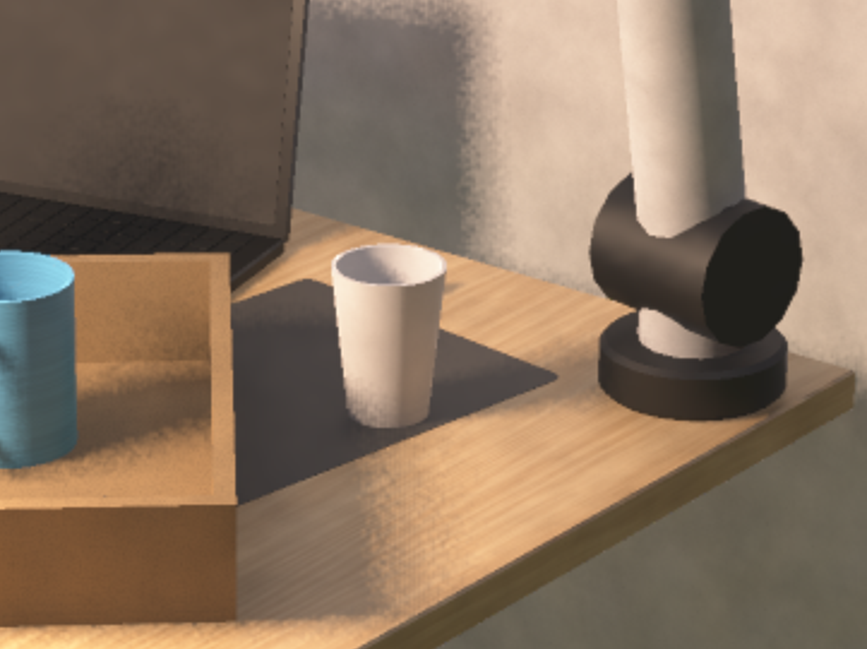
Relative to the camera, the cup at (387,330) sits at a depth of 2.66 m.
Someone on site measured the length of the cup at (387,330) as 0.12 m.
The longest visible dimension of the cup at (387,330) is 0.12 m.
